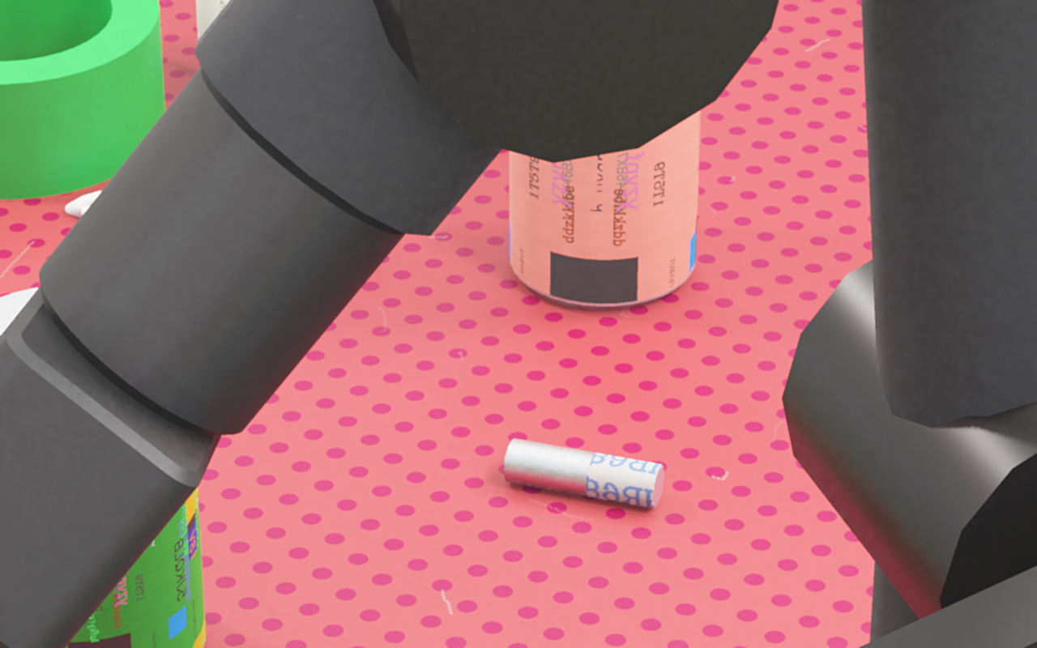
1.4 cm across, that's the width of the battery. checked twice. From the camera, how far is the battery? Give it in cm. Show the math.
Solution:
True size = 1.4 cm (from the question)
Opposite edges: (579, 494), (587, 451)
Size in pixels = √((587 − 579)² + (494 − 451)²) = 44 px
Focal length ≈ 3720 px
Distance = focal length × true size ÷ size in pixels = 3720 × 1.4 ÷ 44 = 118.4 cm
